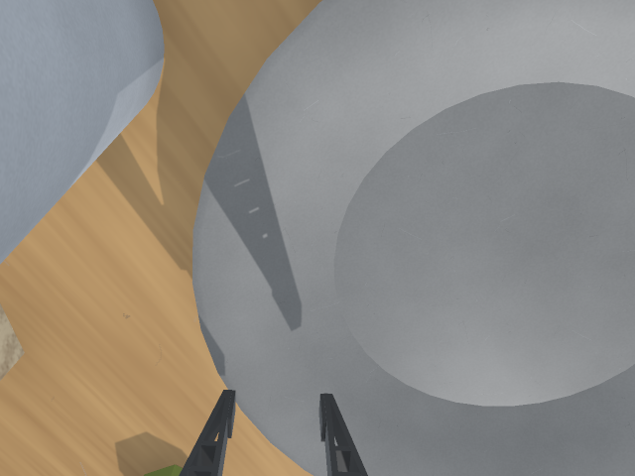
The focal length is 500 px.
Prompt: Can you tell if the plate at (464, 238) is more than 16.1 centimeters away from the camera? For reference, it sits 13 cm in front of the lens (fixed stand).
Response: No

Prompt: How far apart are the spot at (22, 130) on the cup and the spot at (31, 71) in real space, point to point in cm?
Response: 0.7 centimeters

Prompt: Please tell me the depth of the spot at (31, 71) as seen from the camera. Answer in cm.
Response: 4.9 centimeters

